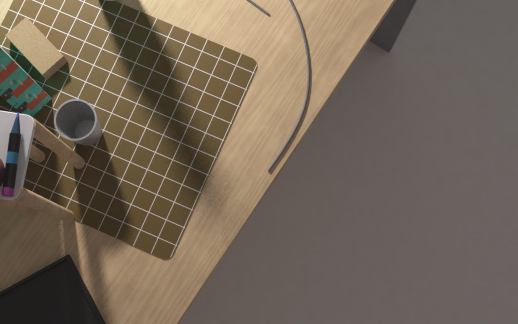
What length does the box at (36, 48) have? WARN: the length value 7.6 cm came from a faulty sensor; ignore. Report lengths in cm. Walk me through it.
Depth ~ 135.7 cm
Edge pixels: (16, 26), (57, 70)
Span in pixels = sqrt((57 - 16)**2 + (70 - 26)**2) = 60 px
Focal length ~ 810 px
True span = depth * span in pixels / focal length = 135.7 * 60 / 810 = 10.1 cm
